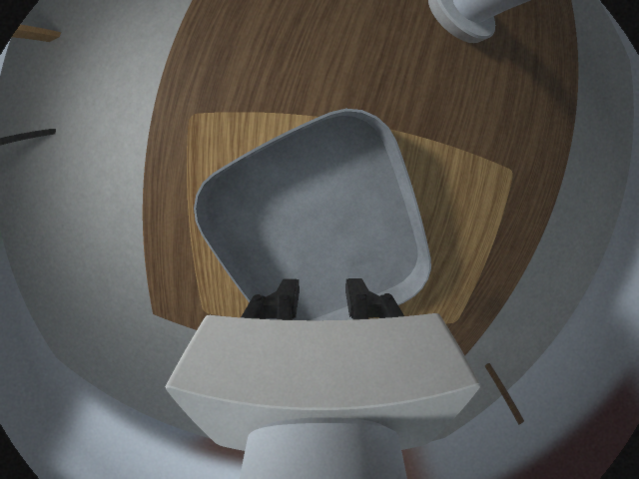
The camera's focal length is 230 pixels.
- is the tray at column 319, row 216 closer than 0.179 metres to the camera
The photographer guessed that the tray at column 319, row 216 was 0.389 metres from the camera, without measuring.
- no
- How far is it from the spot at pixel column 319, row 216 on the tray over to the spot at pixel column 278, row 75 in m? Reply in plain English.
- In the real scene, the spot at pixel column 319, row 216 on the tray and the spot at pixel column 278, row 75 are separated by 0.153 metres, point to point.
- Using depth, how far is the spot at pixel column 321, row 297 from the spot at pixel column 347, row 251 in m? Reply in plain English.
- In the real scene, the spot at pixel column 321, row 297 and the spot at pixel column 347, row 251 are separated by 0.07 metres, point to point.
